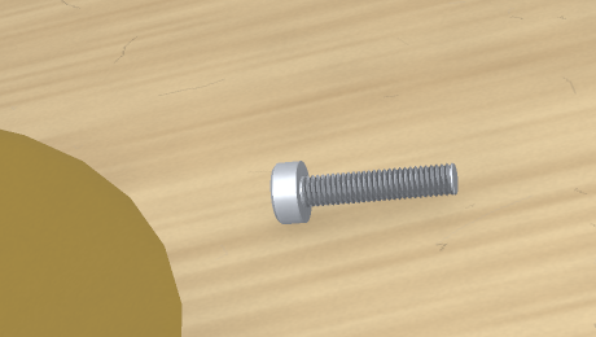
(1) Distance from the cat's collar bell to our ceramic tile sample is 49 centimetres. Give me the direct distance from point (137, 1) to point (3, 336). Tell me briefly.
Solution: approx 12.6 centimetres
